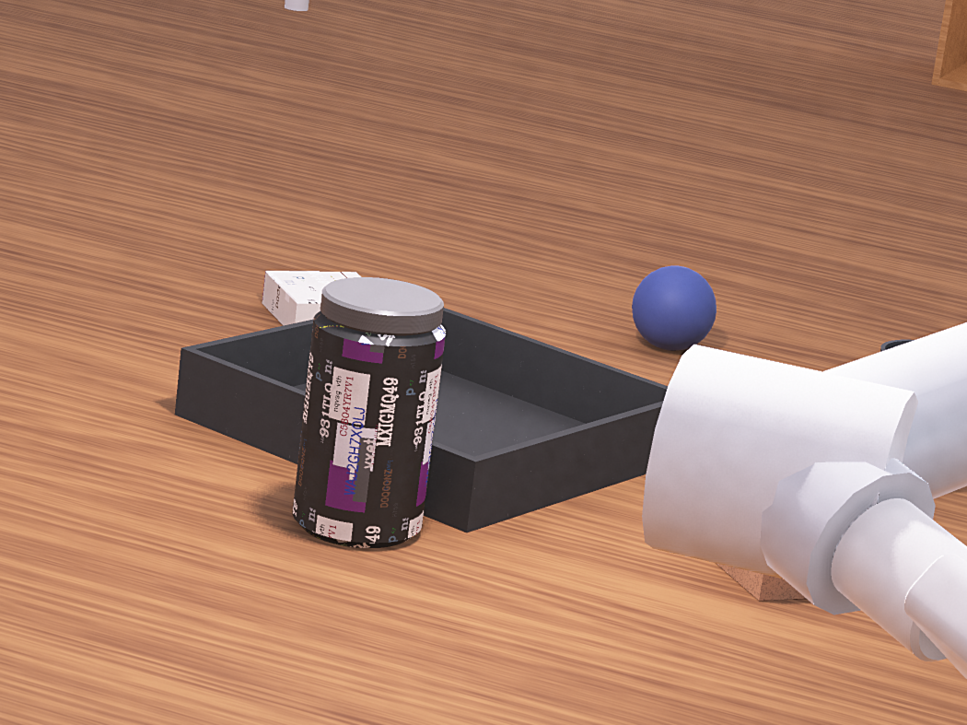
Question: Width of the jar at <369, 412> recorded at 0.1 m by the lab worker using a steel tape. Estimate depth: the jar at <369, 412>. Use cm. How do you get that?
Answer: Real span ≈ 10.0 cm (as stated)
Edge pixels: (303, 405), (433, 420)
Span in pixels = sqrt((433 - 303)^2 + (420 - 405)^2) = 131 px
Focal length ≈ 2820 px
Depth = focal length * real span / span in pixels = 2820 * 10.0 / 131 = 215.3 cm
